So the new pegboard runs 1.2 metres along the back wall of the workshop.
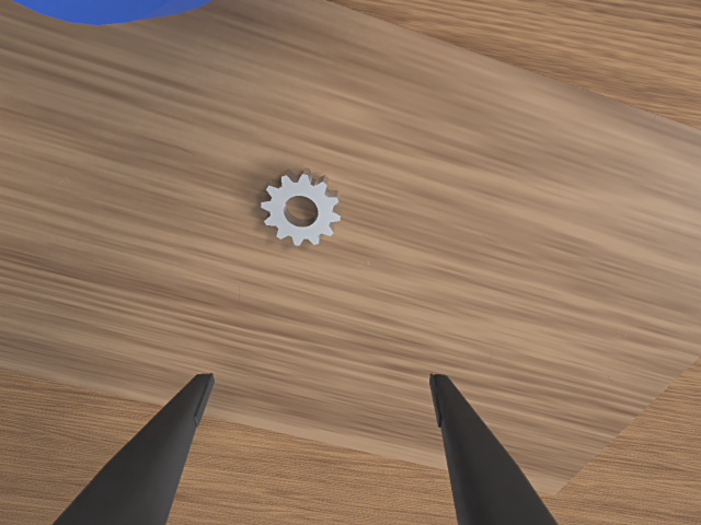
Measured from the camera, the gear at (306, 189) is 0.212 metres away.
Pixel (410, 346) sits 0.277 metres from the camera.
